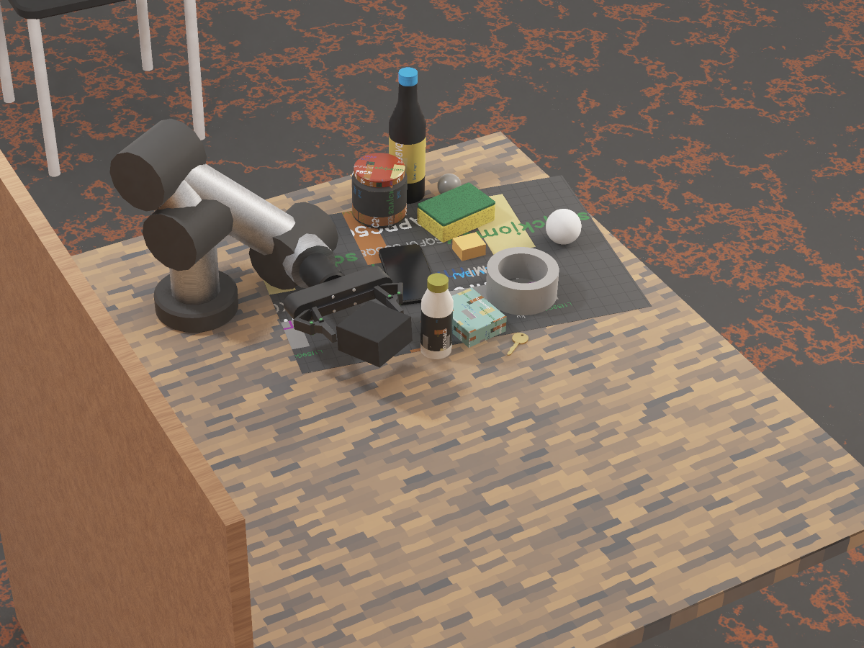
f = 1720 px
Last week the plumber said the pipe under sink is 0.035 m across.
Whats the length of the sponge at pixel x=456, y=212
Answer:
0.12 m
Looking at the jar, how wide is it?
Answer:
0.09 m
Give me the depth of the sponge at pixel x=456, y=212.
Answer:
2.75 m
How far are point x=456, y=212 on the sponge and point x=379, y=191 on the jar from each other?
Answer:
0.13 m
